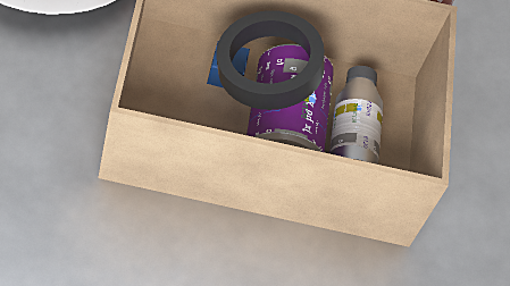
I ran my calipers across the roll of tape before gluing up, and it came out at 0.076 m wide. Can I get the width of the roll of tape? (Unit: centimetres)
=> 7.6 cm
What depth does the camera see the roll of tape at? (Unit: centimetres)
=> 89.1 cm
